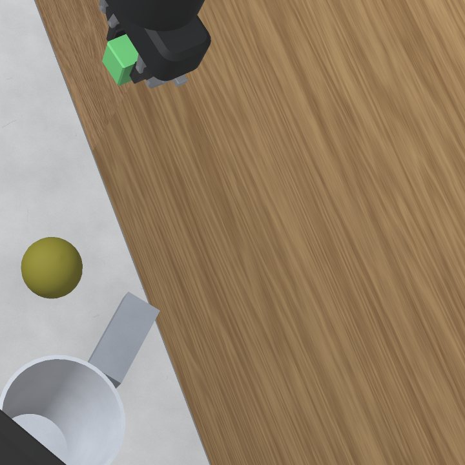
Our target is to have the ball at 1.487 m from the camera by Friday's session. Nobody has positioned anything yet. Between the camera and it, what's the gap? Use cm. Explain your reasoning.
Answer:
Real size ≈ 4.7 cm
Opposite edges: (21, 268), (82, 268)
Size in the image = 82 - 21 = 61 px
Focal length ≈ 1230 px
Depth = focal length · real size / size in the image = 1230 · 4.7 / 61 = 94.8 cm
